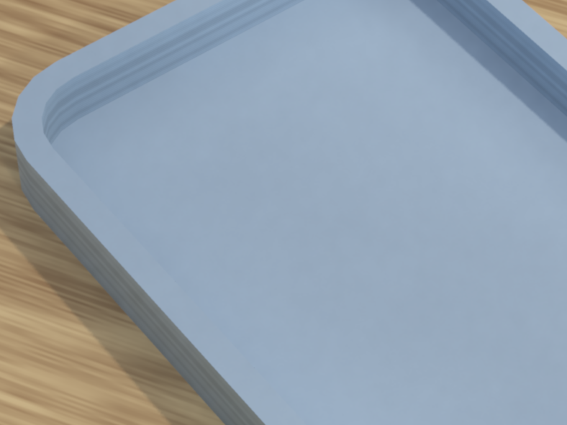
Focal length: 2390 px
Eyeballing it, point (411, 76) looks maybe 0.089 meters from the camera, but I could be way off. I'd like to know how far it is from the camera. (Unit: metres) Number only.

0.623

